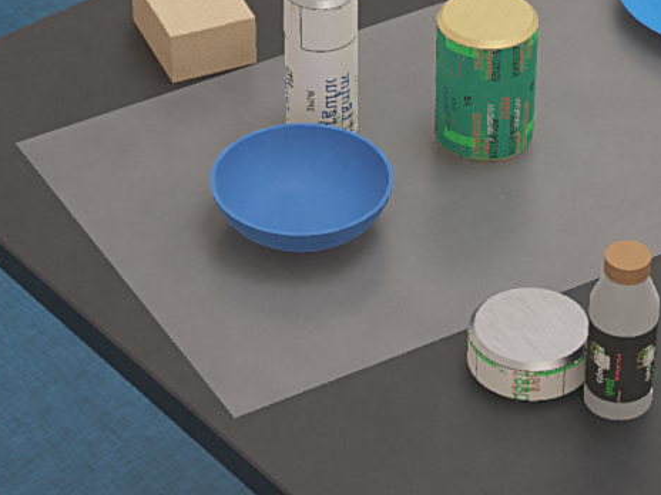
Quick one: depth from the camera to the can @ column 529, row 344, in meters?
1.91

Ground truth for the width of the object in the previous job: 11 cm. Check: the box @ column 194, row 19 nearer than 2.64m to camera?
Yes

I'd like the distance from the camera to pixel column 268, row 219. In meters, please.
2.06

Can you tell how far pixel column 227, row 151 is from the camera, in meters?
2.07

